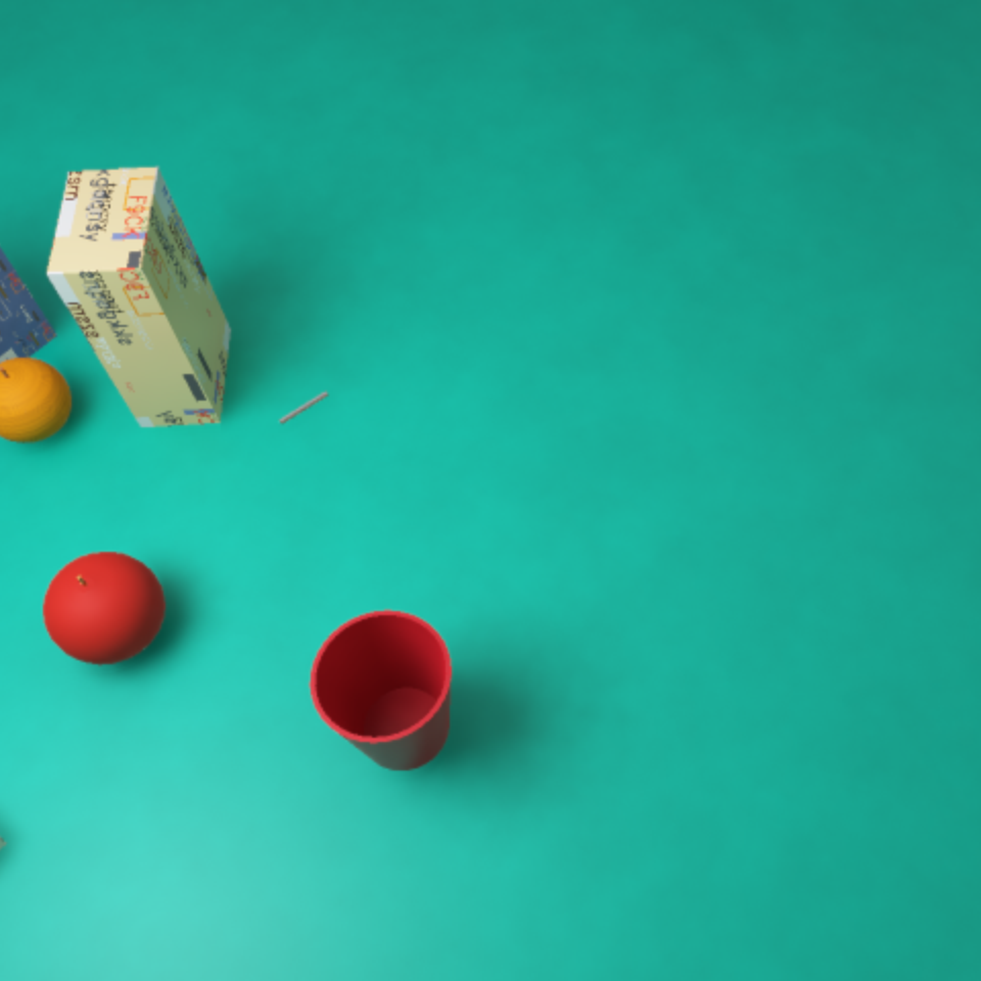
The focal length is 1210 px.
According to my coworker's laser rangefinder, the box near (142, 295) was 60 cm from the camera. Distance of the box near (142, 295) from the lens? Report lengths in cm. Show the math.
Depth ≈ 60.0 cm, as given
Answer: 60.0 cm
